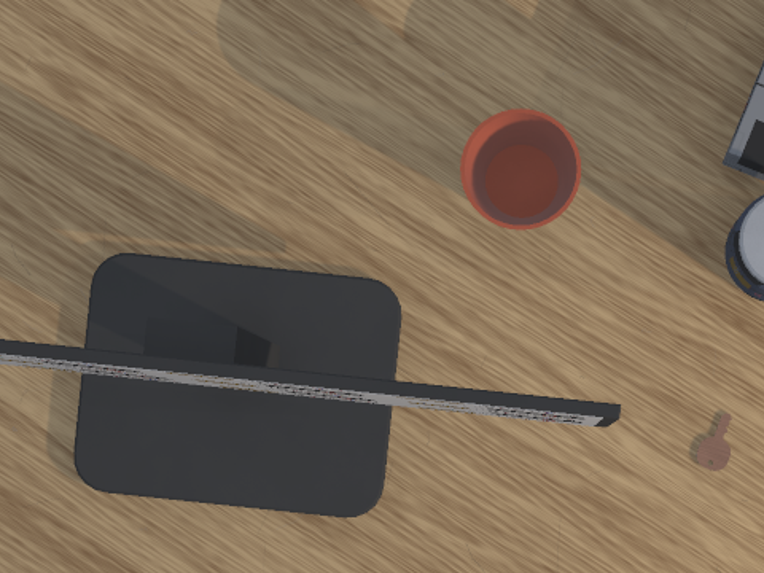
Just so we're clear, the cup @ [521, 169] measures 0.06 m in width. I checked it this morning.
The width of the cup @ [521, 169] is 0.06 m.
